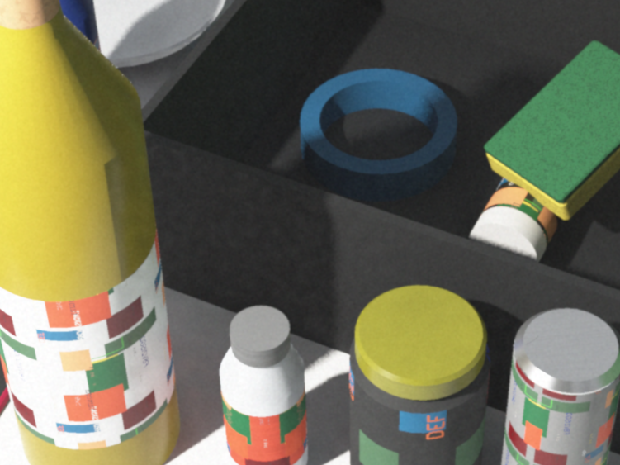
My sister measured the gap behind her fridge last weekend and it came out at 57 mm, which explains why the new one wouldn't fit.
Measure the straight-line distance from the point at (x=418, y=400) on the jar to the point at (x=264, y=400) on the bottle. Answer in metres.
about 0.082 m
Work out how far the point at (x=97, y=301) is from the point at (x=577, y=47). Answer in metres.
about 0.457 m
